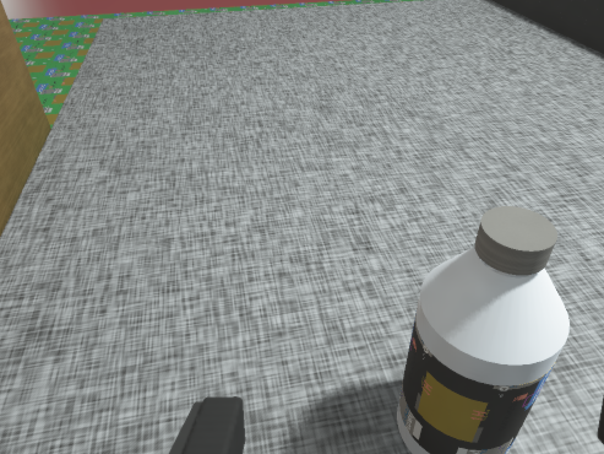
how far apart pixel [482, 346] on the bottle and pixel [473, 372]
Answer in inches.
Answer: About 0.6 inches
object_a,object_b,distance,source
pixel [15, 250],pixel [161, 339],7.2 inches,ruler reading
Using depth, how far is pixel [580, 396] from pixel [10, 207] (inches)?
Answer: About 36.8 inches
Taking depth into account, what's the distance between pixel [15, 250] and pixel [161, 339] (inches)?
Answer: 7.2 inches
